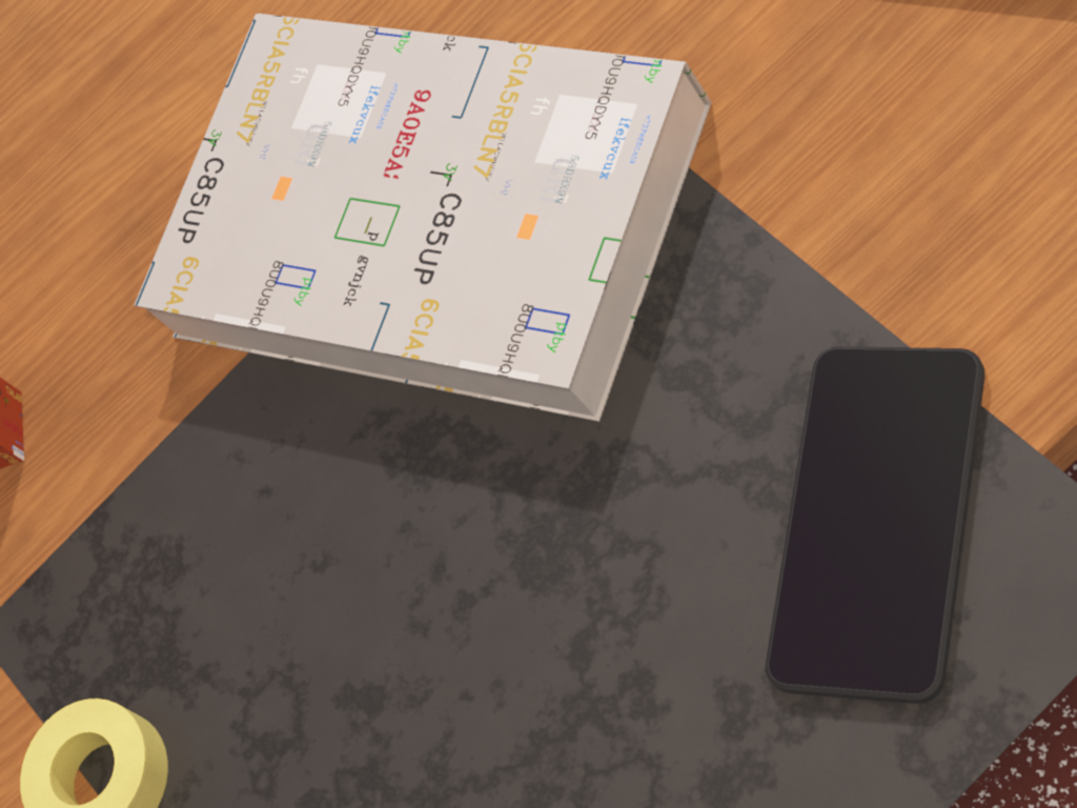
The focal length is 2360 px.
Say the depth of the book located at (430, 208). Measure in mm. Its depth is about 1025 millimeters.
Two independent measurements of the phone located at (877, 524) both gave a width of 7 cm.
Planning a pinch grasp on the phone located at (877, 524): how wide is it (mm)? From what you told me, 70 millimeters.
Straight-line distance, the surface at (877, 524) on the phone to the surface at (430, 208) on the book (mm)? I get 247 millimeters.
